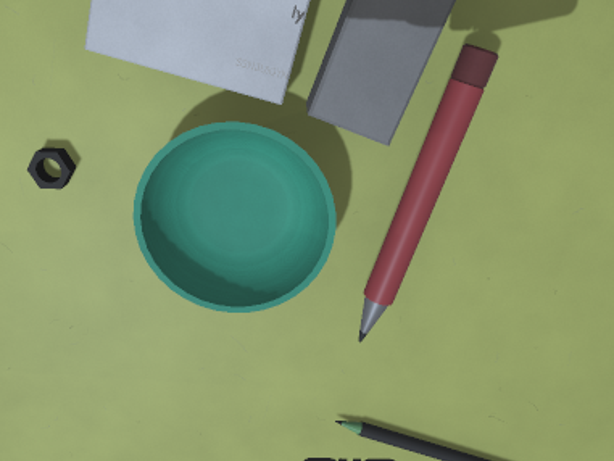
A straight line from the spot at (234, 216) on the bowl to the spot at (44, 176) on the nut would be 8.4cm long.
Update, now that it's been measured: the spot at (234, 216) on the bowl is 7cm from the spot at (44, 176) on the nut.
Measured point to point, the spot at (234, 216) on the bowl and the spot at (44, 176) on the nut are 7cm apart.
